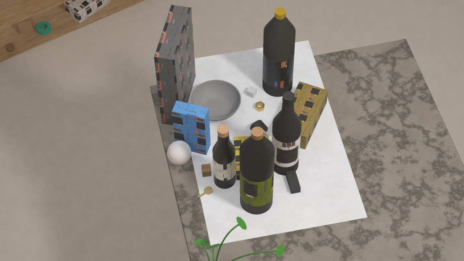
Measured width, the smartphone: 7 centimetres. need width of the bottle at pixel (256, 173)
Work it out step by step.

Depth ≈ 242.2 cm
Edges: (239, 170), (273, 170)
Span in the image = 273 - 239 = 34 px
Focal length ≈ 960 px
Actual span = depth · span in the image / focal length = 242.2 · 34 / 960 = 8.6 cm
